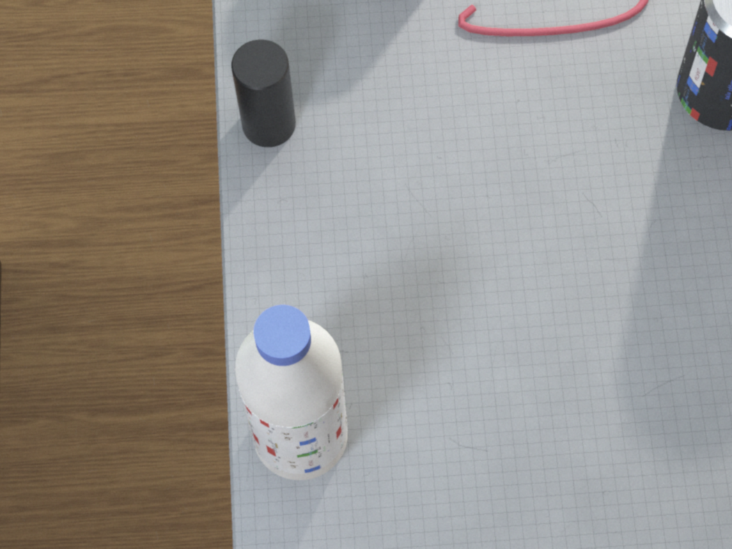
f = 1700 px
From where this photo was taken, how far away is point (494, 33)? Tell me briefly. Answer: About 117.2 centimeters.
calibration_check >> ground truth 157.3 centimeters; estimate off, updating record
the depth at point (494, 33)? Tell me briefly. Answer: I'll go with the given 157.3 centimeters.
